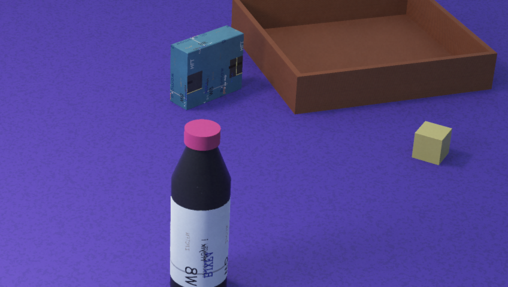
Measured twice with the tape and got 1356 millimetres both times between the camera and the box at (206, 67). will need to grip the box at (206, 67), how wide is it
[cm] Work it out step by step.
Distance from the camera ~ 135.6 cm, as given
Endpoints: (170, 80), (242, 55)
Size in the image = sqrt((242 - 170)**2 + (80 - 55)**2) = 76 px
Focal length ~ 1180 px
Real size = distance from the camera * size in the image / focal length = 135.6 * 76 / 1180 = 8.7 cm
